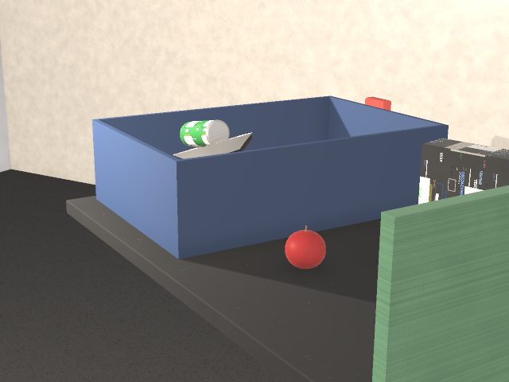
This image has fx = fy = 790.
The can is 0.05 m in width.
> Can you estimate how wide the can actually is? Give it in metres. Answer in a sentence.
The width across the can works out to 0.05 m.
